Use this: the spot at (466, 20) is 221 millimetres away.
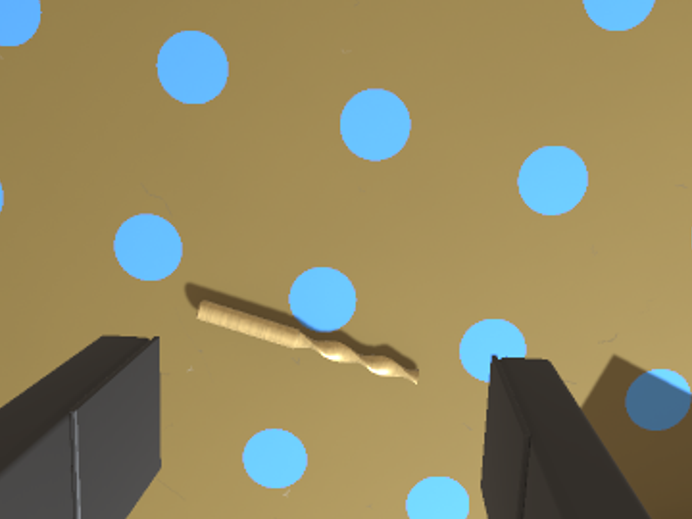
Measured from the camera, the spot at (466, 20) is 221 millimetres away.
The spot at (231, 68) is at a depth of 227 millimetres.
